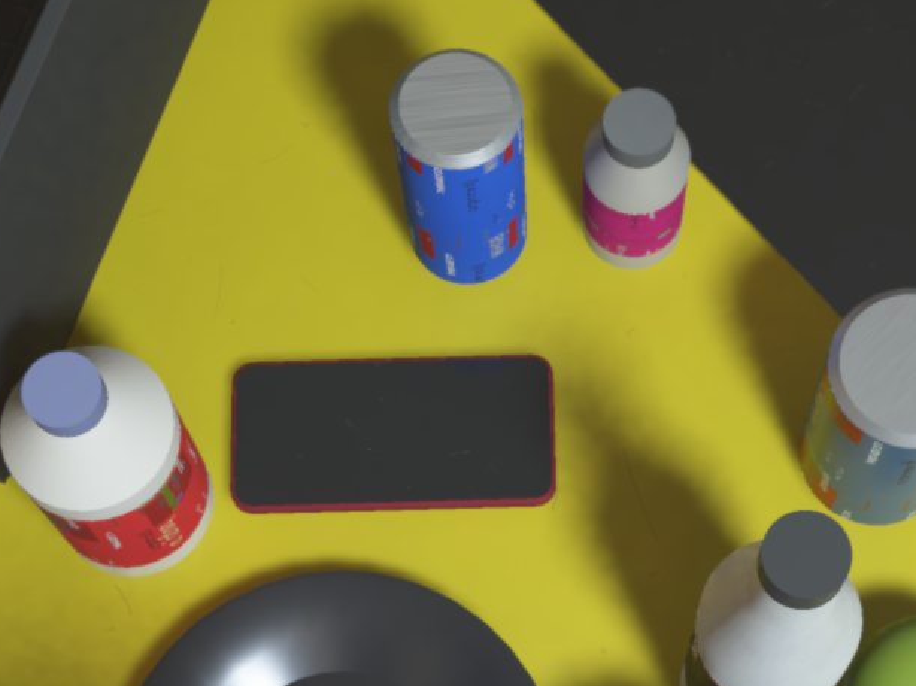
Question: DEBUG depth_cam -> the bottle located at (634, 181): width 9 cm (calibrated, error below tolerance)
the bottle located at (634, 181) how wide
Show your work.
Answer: Actual size = 9.0 cm (from the question)
There's nothing to calculate: the width is 9.0 cm.
